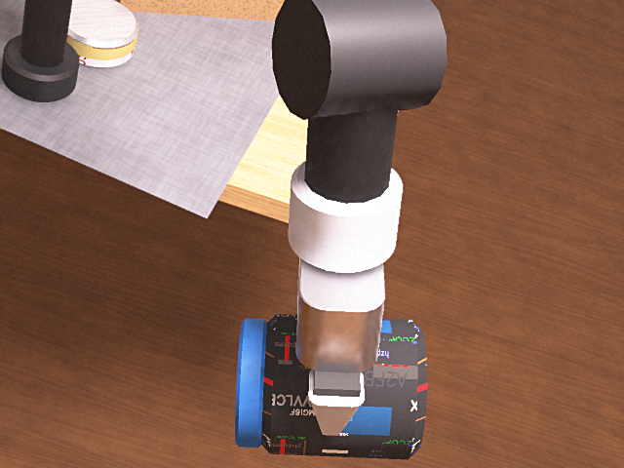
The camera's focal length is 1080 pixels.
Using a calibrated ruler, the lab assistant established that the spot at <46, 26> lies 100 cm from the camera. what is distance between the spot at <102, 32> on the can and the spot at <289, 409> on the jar about 62.8 cm
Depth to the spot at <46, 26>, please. 100 cm
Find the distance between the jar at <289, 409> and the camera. about 58.1 cm
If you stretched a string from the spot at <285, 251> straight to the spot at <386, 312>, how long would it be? about 20.9 cm
